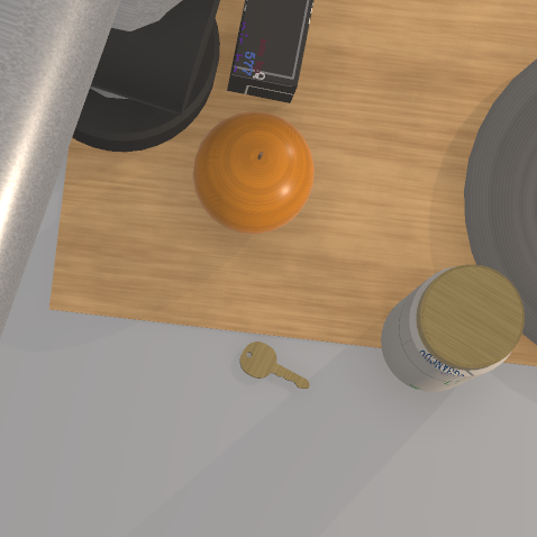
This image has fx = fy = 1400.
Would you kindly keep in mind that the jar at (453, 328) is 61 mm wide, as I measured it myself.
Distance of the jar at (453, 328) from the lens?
790 mm.
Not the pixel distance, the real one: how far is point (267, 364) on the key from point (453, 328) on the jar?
139 mm.
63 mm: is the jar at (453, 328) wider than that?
No.
